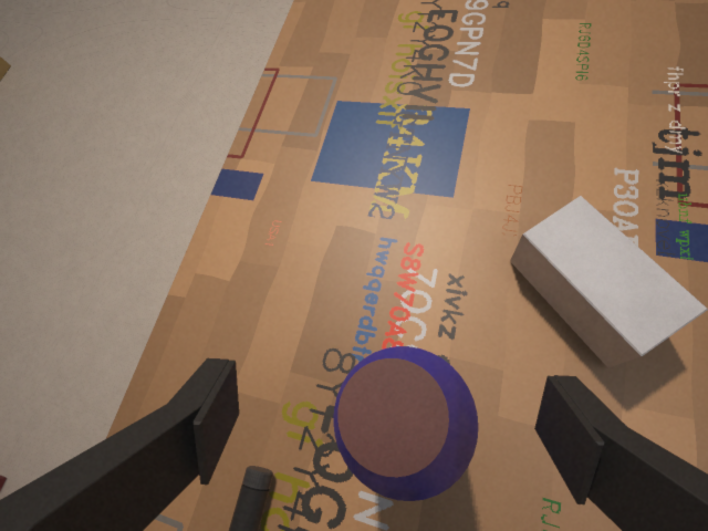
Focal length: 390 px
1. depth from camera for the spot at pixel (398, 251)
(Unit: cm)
30 centimeters
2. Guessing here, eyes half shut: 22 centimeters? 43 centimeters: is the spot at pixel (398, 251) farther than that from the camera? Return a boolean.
False
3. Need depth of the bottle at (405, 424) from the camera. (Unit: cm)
10 centimeters
